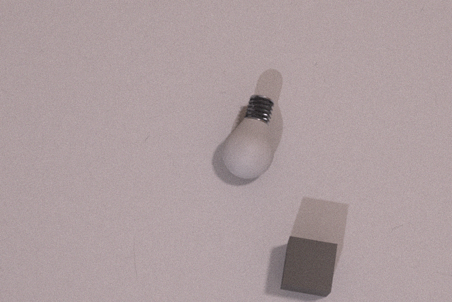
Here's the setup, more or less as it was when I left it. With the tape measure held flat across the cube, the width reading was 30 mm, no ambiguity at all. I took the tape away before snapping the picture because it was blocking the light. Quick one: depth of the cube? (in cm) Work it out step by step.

True span = 3.0 cm (given)
Edge pixels: (284, 262), (333, 270)
Span in the image = sqrt((333 - 284)^2 + (270 - 262)^2) = 50 px
Focal length ≈ 830 px
Distance = focal length * true span / span in the image = 830 * 3.0 / 50 = 49.8 cm
